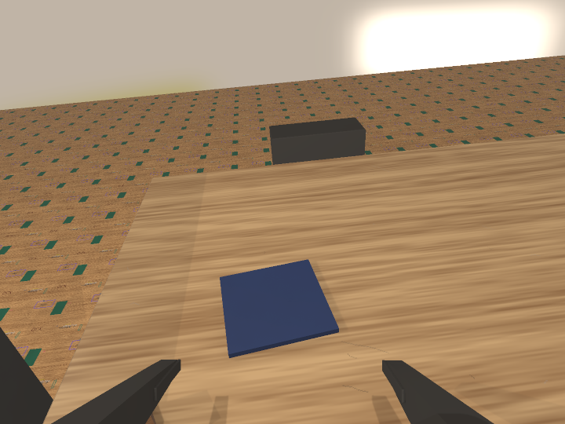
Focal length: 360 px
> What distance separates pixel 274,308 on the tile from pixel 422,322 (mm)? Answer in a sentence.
In the real scene, pixel 274,308 on the tile and pixel 422,322 are separated by 116 millimetres, point to point.
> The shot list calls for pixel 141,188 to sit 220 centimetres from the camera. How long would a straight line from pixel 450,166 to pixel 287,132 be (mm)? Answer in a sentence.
The vector from pixel 450,166 to pixel 287,132 has a length of 1428 millimetres.
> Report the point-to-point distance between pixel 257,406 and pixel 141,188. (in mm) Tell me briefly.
The straight-line distance between pixel 257,406 and pixel 141,188 is 2374 millimetres.
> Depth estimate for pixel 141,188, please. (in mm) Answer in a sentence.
Seen from the camera, pixel 141,188 lies at a depth of 2409 millimetres.
